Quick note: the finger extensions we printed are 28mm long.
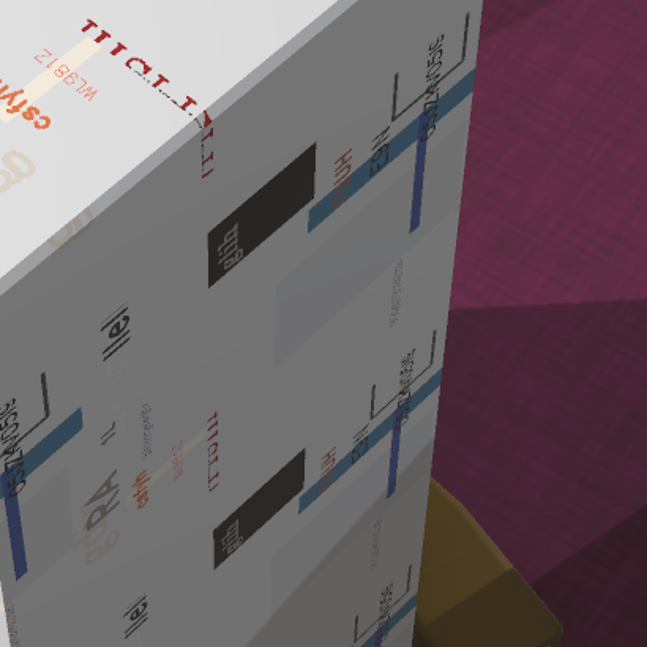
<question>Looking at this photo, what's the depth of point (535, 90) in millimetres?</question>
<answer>460mm.</answer>
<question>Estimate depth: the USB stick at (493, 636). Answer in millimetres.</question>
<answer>396mm.</answer>
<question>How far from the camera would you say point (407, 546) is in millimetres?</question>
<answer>348mm.</answer>
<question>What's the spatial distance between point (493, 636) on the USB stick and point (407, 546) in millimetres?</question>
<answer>52mm.</answer>
